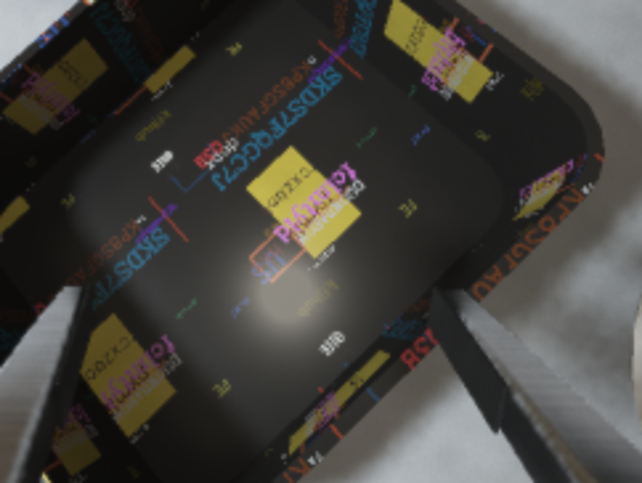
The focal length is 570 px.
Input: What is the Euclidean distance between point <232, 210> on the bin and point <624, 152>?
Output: about 17.2 cm
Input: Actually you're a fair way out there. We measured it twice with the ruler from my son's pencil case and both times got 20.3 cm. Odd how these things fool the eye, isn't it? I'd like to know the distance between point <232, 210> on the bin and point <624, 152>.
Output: 20.3 cm
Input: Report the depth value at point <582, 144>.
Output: about 23.1 cm
